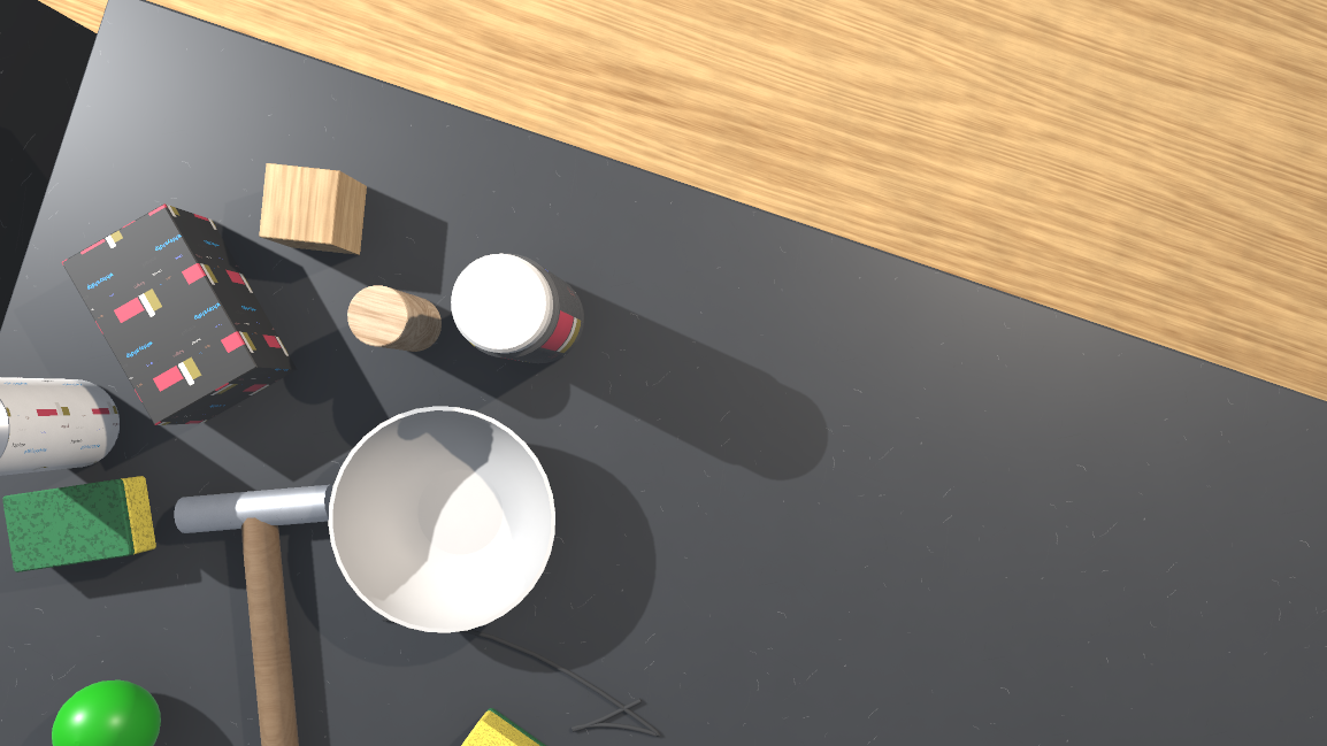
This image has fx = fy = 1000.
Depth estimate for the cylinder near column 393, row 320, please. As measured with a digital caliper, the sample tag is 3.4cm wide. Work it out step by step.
Real span ≈ 3.9 cm
Edges: (386, 347), (402, 292)
Span in pixels = √((402 − 386)² + (347 − 292)²) = 57 px
Distance = focal length × real span / span in pixels = 1000 × 3.9 / 57 = 68.4 cm
